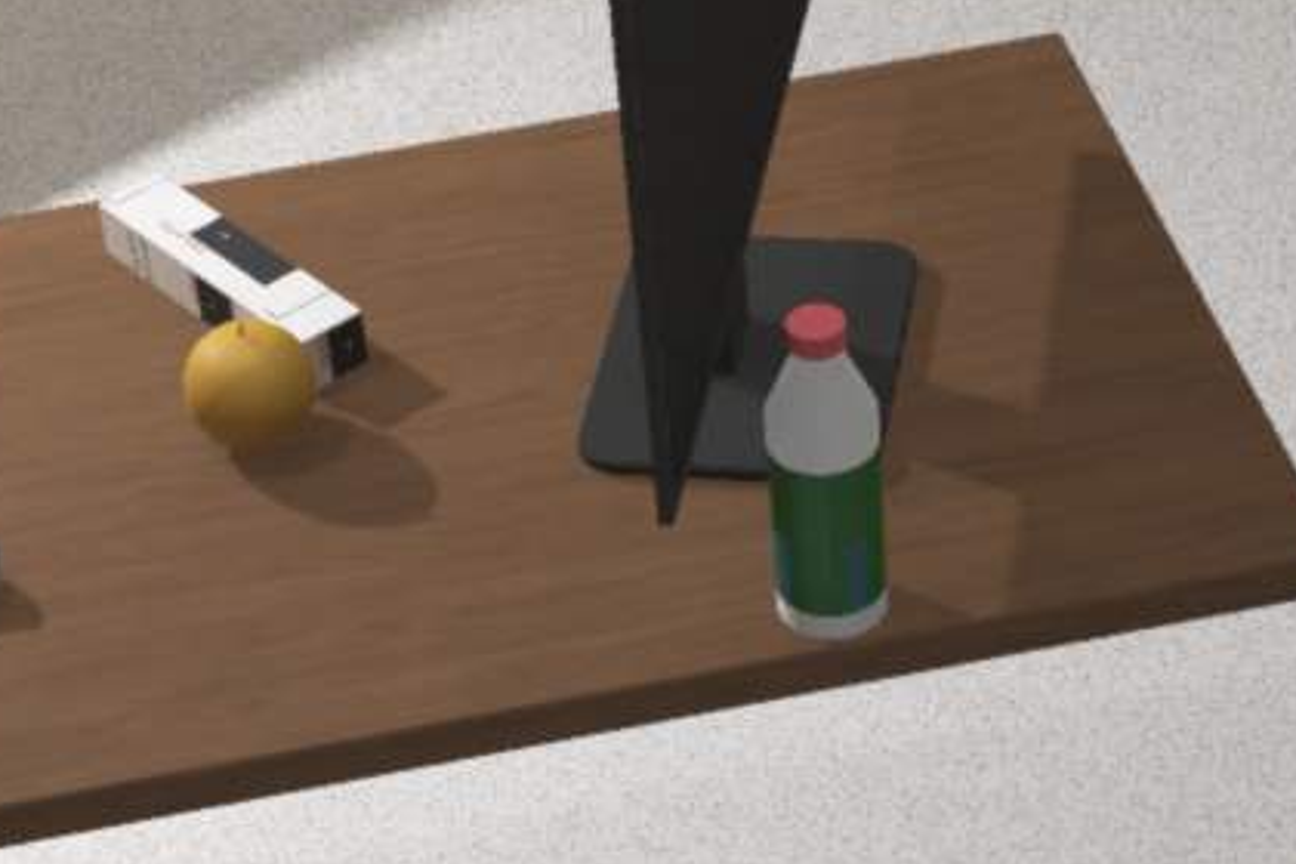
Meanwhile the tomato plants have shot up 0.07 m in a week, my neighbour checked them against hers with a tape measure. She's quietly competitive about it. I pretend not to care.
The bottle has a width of 0.06 m.
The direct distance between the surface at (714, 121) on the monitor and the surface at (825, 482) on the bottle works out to 0.21 m.
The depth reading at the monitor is 2.05 m.
